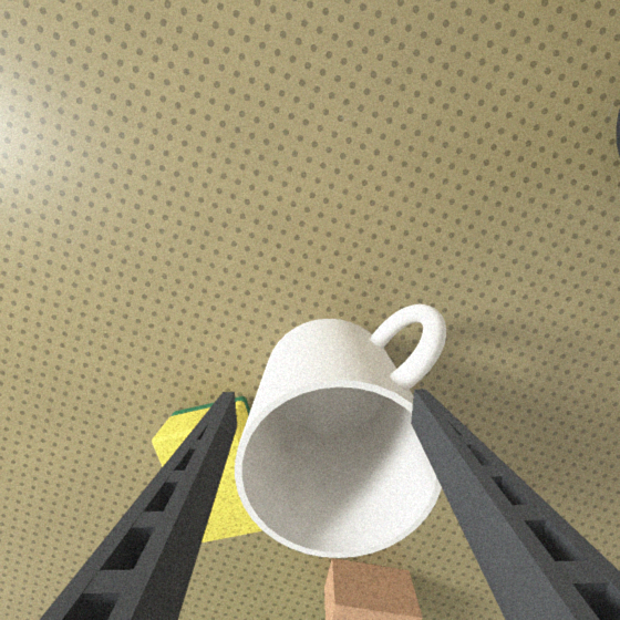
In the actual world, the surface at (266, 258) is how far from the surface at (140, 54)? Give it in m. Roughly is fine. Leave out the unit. 0.13
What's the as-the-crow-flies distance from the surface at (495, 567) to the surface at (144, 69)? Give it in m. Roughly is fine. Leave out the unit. 0.26
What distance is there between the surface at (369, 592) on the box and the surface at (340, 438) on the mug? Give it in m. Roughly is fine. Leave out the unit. 0.13
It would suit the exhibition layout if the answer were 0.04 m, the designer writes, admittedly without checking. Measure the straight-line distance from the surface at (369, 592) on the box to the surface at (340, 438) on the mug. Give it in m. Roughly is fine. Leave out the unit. 0.13
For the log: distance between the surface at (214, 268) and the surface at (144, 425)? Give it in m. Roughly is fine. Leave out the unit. 0.13
